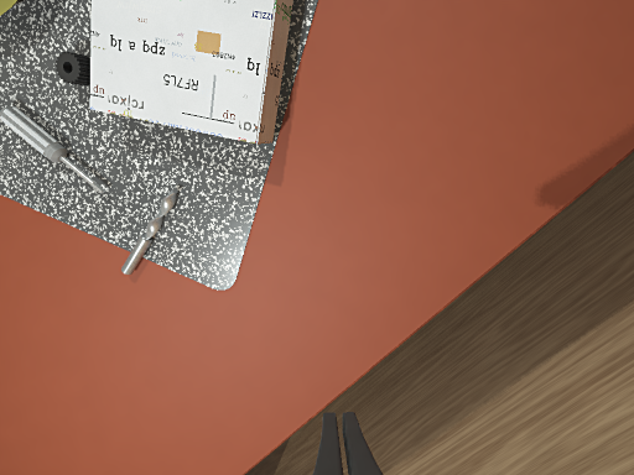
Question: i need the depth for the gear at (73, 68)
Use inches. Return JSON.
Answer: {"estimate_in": 11.2}

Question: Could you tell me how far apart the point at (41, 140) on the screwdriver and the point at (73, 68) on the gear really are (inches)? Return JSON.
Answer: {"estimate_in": 2.5}

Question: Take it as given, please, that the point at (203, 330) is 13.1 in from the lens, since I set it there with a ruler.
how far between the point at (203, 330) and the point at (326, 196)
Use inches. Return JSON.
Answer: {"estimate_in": 6.1}

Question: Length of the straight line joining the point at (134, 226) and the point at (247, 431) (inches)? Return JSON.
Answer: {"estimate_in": 7.7}

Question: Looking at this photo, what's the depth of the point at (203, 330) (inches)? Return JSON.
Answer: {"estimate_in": 13.1}

